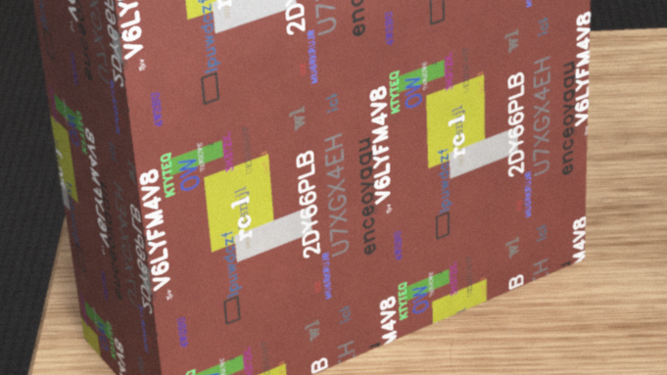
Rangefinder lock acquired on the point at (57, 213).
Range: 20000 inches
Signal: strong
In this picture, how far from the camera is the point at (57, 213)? 20000 inches can't be right. It looks like about 78.9 inches.
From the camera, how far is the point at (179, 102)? ~22.3 inches
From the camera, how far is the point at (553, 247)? ~27 inches
